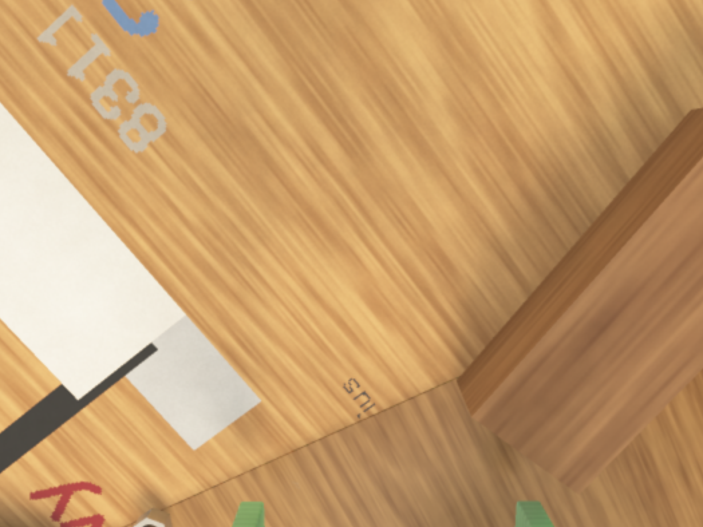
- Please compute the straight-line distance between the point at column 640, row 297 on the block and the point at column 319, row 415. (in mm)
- About 92 mm, straight-line.
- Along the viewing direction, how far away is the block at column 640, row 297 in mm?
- About 119 mm from the camera.
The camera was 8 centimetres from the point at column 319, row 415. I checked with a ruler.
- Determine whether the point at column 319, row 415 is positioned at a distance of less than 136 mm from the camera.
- yes
